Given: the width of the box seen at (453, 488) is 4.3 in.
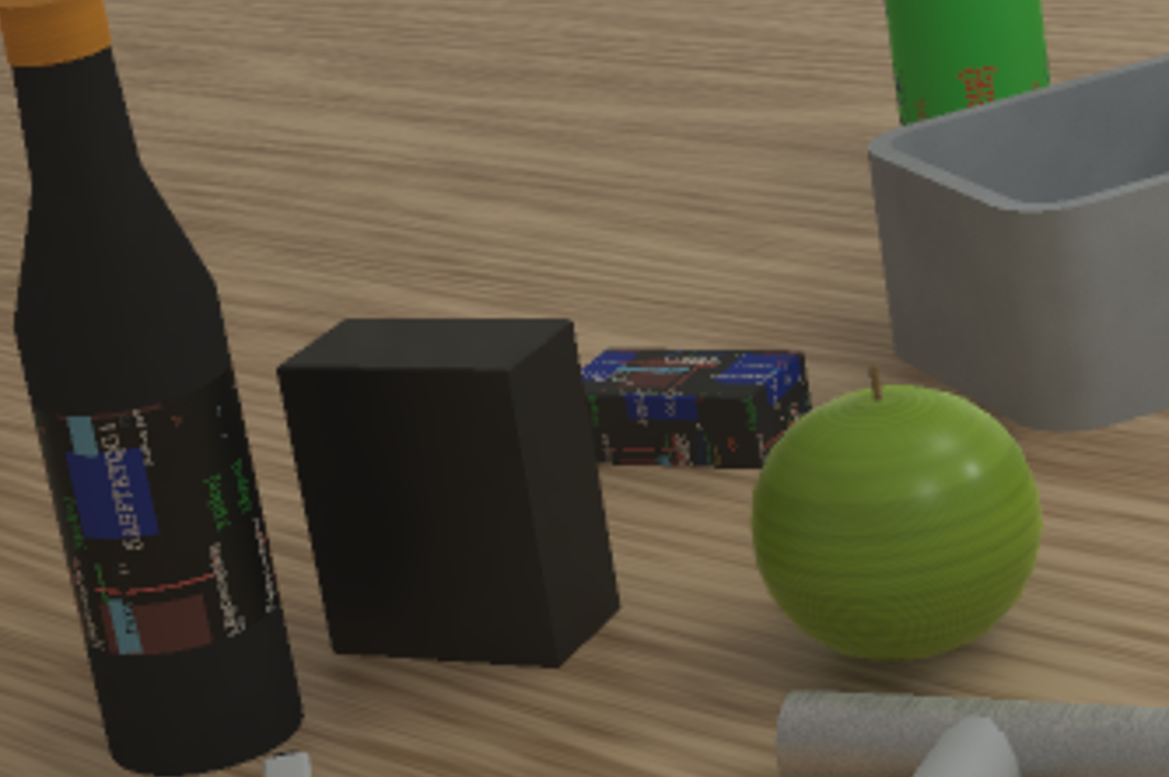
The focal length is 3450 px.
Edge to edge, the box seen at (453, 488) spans 4.3 in.
